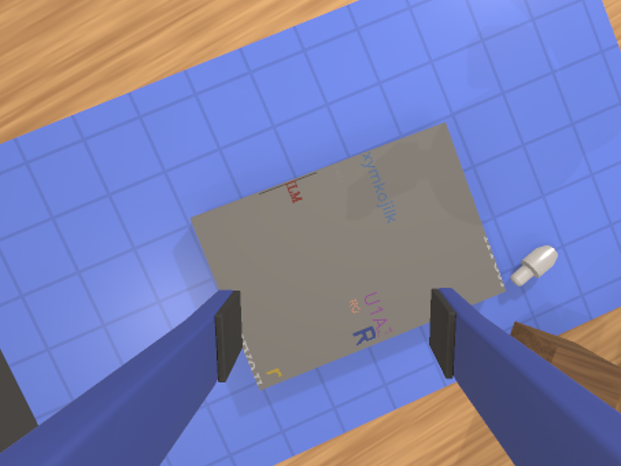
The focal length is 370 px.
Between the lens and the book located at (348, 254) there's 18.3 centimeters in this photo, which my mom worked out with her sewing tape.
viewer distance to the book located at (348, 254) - 18.3 centimeters
